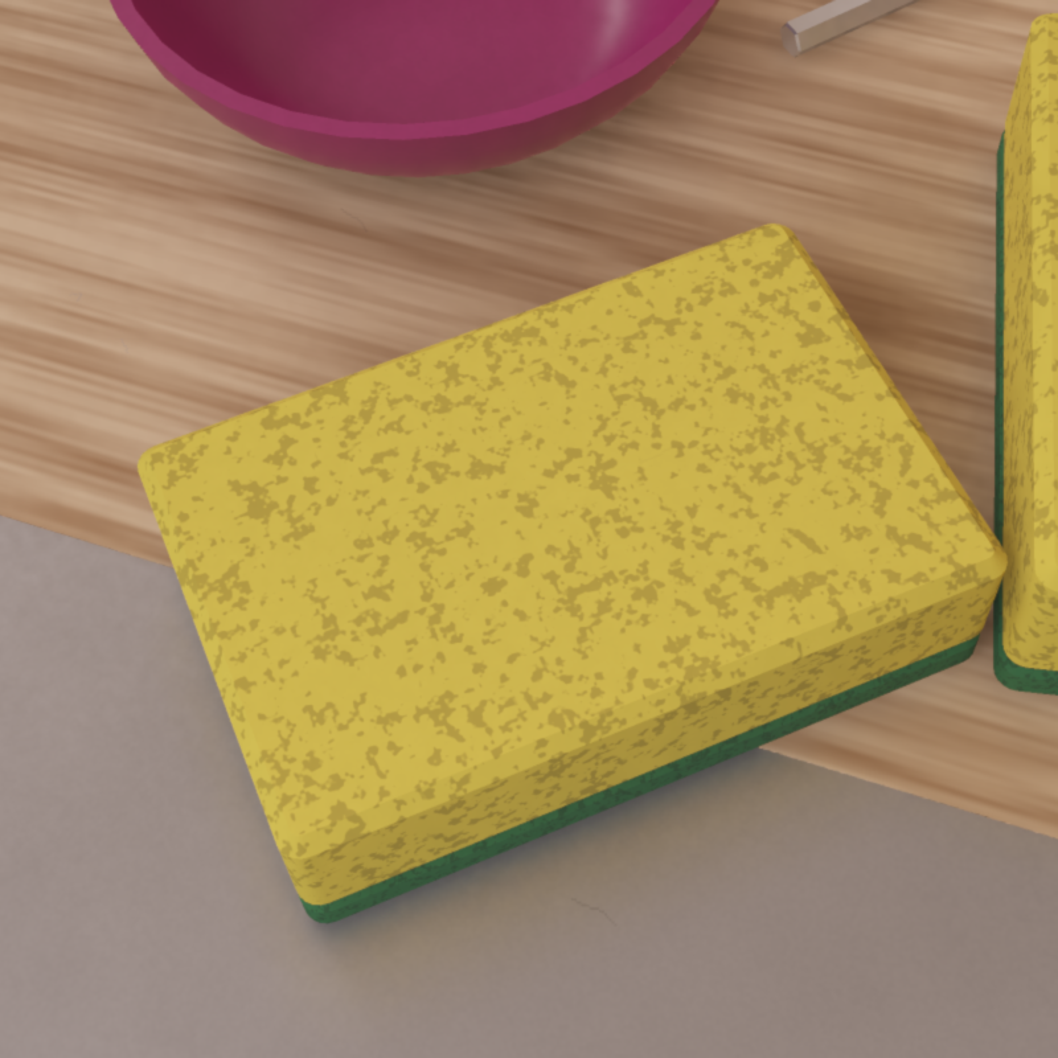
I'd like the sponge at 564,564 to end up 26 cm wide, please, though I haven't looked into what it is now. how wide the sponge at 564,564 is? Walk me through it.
Distance: about 23.6 cm
Opposite edges: (491, 324), (673, 780)
Size in the image = sqrt((673 - 491)^2 + (780 - 324)^2) = 491 px
Focal length: about 1790 px
True size = distance * size in the image / focal length = 23.6 * 491 / 1790 = 6.5 cm
